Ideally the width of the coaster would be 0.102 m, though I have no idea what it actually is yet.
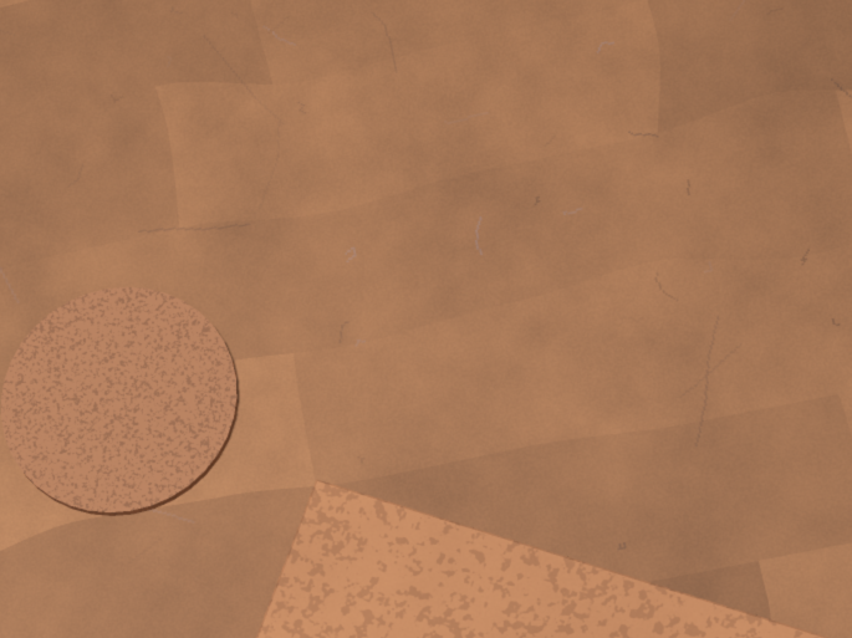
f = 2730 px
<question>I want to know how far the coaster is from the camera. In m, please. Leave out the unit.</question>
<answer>0.968</answer>
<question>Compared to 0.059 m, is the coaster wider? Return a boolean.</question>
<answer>True</answer>
